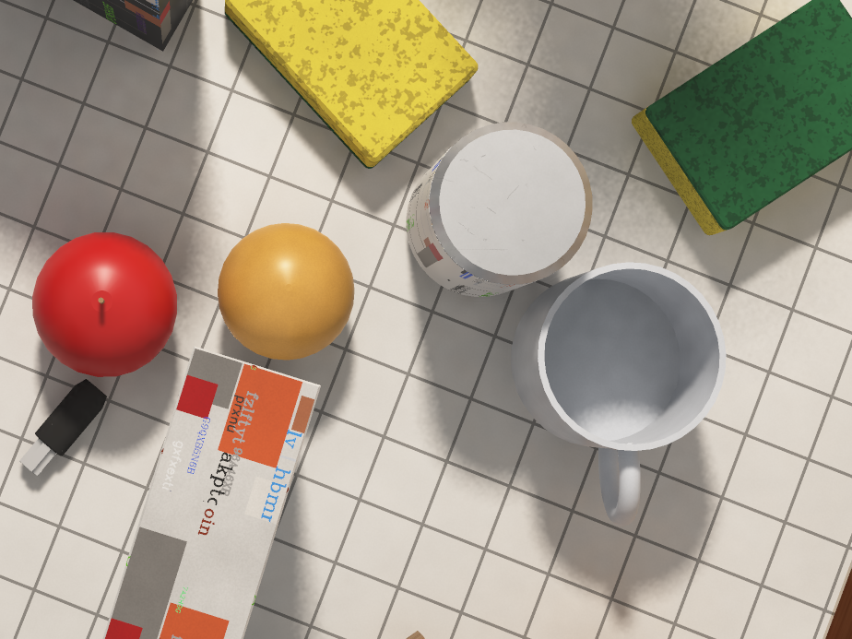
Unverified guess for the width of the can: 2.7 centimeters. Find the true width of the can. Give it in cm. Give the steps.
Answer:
Distance from the camera ≈ 90.9 cm
Opposite edges: (467, 133), (527, 283)
Apparent size = √((527 − 467)² + (283 − 133)²) = 162 px
Focal length ≈ 2020 px
True size = distance from the camera × apparent size / focal length = 90.9 × 162 / 2020 = 7.3 cm
